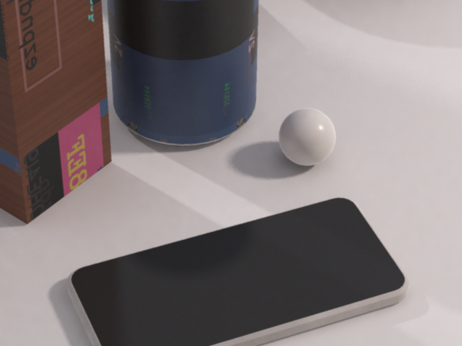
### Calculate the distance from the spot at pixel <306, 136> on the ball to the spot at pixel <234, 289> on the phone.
3.8 inches

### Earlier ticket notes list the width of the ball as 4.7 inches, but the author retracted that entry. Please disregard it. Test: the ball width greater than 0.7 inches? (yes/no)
Yes

